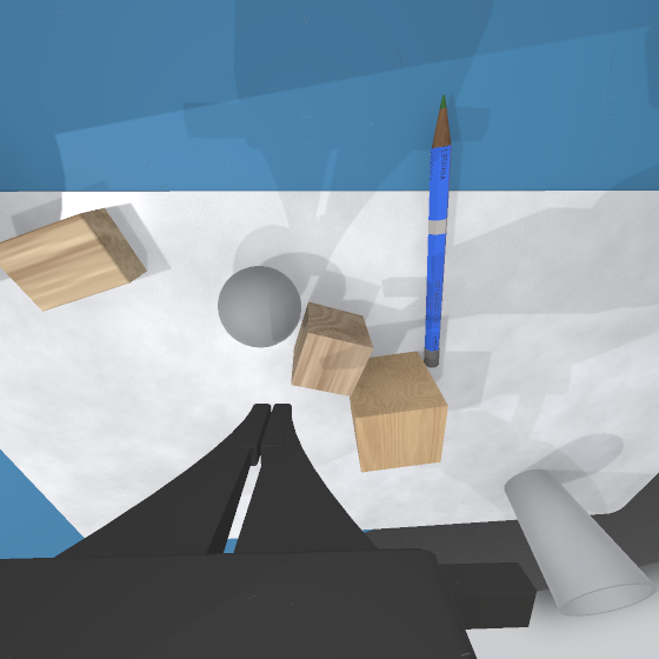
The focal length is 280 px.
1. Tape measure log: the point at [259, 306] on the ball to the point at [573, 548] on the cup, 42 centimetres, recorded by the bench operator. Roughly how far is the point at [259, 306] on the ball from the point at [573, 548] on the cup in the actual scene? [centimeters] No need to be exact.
No need to estimate: it's 42 centimetres.
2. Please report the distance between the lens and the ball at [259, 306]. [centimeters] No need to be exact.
It's 18 centimetres away.
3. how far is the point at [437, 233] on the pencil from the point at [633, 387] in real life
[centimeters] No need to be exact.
32 centimetres
